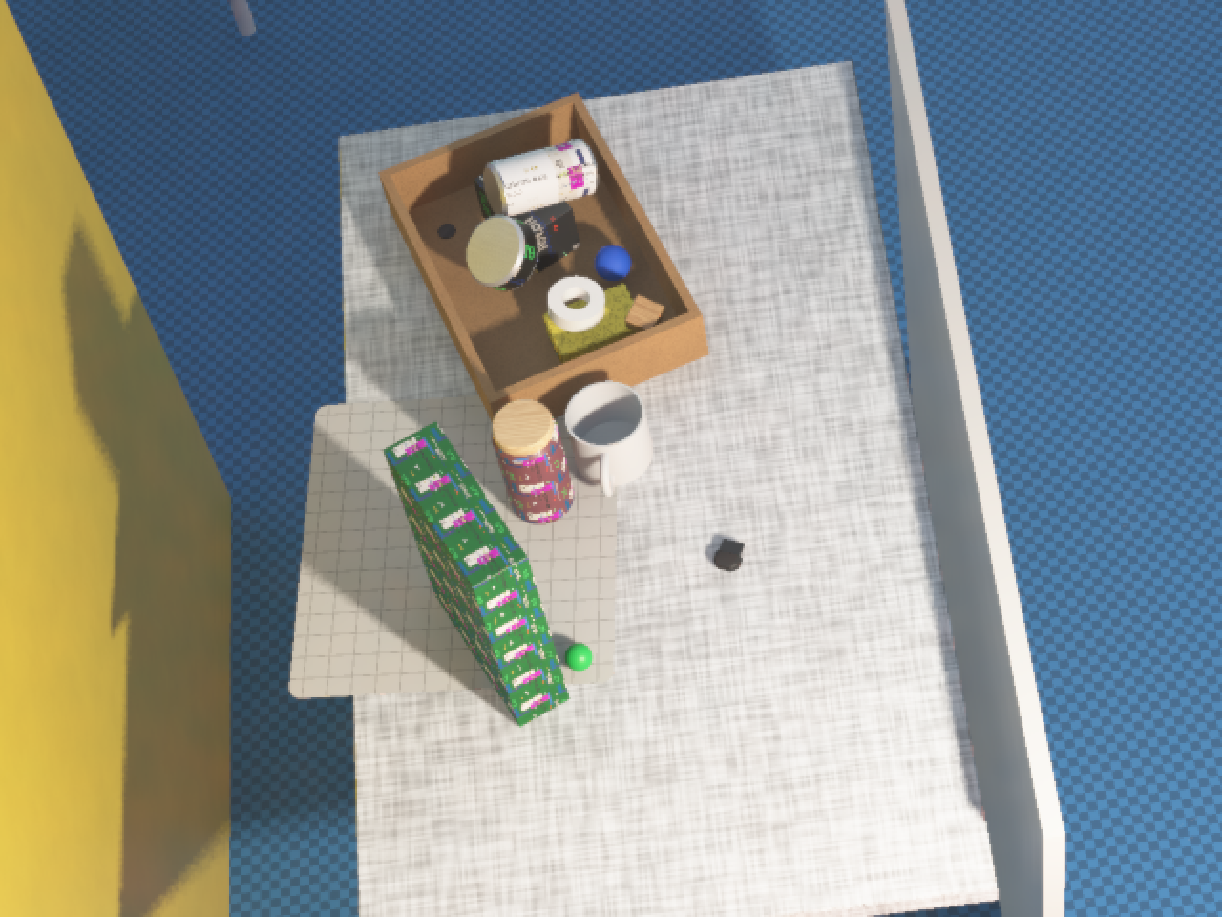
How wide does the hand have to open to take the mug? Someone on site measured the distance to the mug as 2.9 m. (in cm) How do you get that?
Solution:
Distance = 290.0 cm, as given
Edge pixels: (573, 446), (648, 428)
Size in the image = √((648 - 573)² + (446 - 428)²) = 77 px
Focal length ≈ 2690 px
Actual size = distance × size in the image / focal length = 290.0 × 77 / 2690 = 8.3 cm
